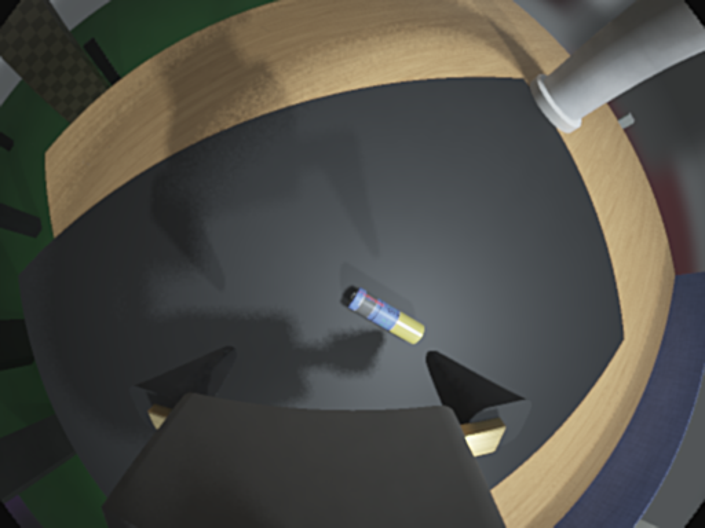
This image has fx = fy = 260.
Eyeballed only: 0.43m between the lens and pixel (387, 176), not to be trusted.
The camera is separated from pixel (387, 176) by 0.18m.
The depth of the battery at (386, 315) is 0.16m.
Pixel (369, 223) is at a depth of 0.18m.
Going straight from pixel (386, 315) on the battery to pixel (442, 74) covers 0.24m.
